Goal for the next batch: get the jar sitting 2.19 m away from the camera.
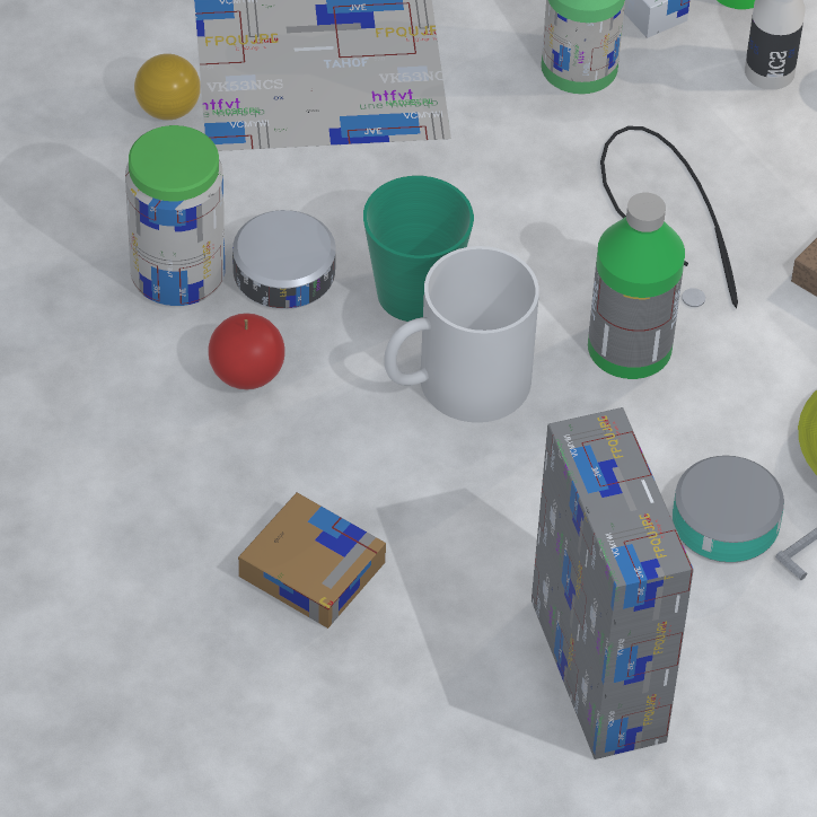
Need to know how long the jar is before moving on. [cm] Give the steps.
Depth: about 285.6 cm
Opposite edges: (173, 125), (177, 305)
Span in pixels = sqrt((177 - 173)^2 + (305 - 125)^2) = 180 px
Focal length: about 3520 px
Actual span = depth * span in pixels / focal length = 285.6 * 180 / 3520 = 14.6 cm
